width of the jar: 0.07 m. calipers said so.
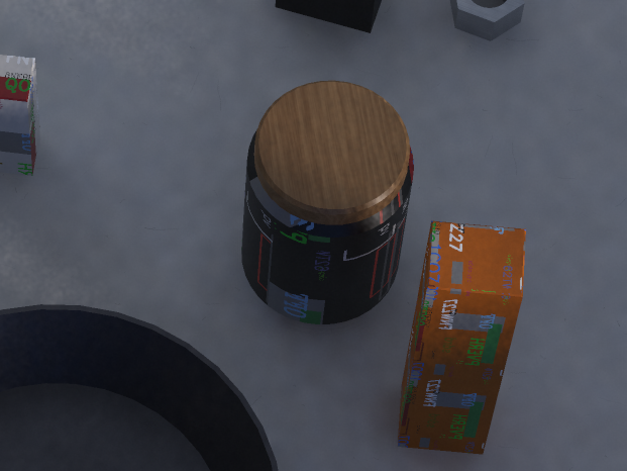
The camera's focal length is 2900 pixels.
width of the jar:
0.07 m
